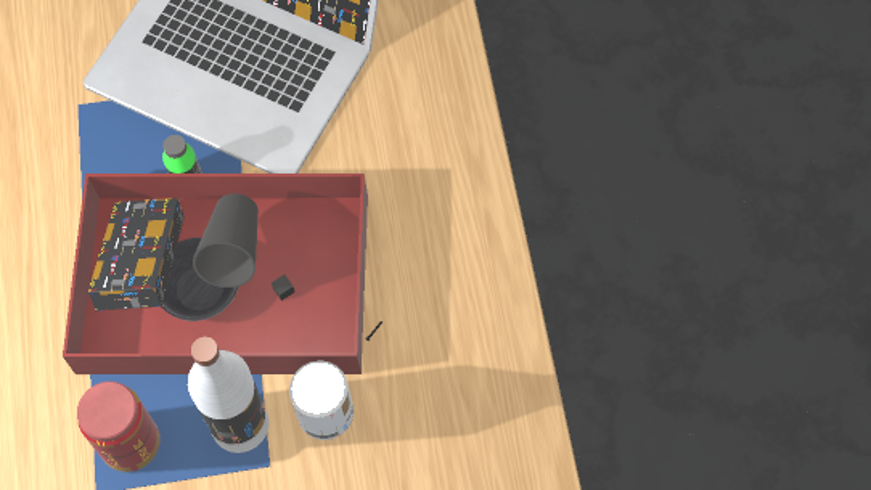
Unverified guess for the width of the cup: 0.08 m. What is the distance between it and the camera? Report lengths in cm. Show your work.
True size ≈ 7.1 cm
Edges: (201, 239), (255, 242)
Size in pixels = √((255 − 201)² + (242 − 239)²) = 54 px
Focal length ≈ 1630 px
Distance from the camera = focal length × true size / size in pixels = 1630 × 7.1 / 54 = 214.3 cm
